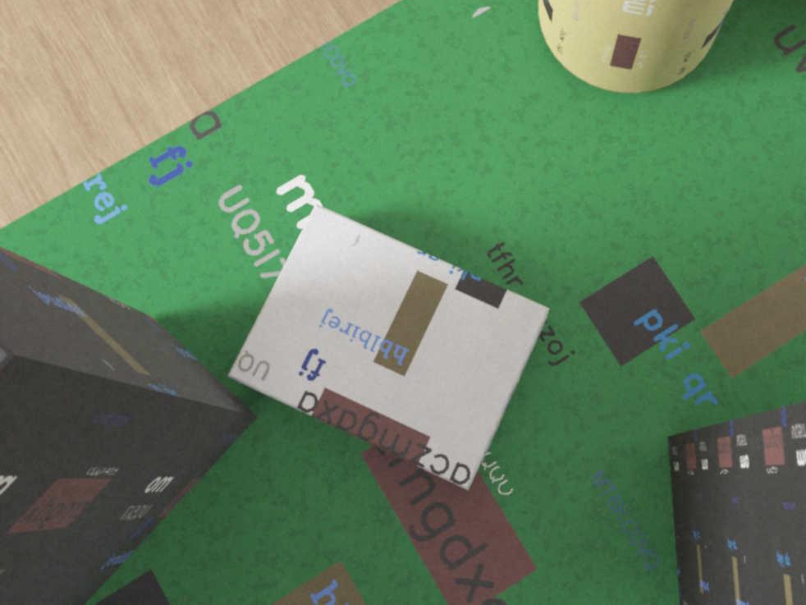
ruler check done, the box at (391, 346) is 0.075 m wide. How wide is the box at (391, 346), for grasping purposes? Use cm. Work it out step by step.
Real span ~ 7.5 cm, as given
There's nothing to calculate: the width is 7.5 cm.
